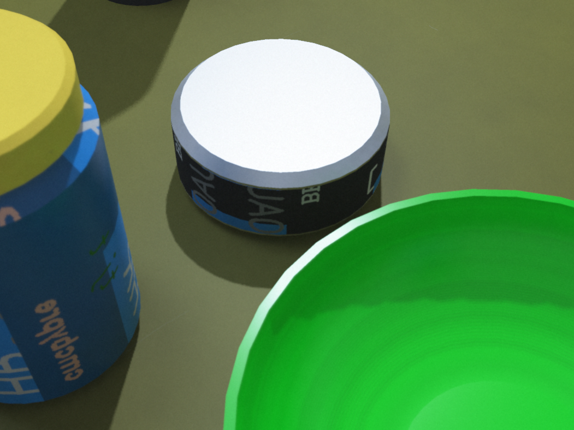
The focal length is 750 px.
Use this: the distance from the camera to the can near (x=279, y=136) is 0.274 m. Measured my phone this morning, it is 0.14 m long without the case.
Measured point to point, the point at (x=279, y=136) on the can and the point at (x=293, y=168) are 0.017 m apart.
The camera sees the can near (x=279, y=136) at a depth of 0.274 m.
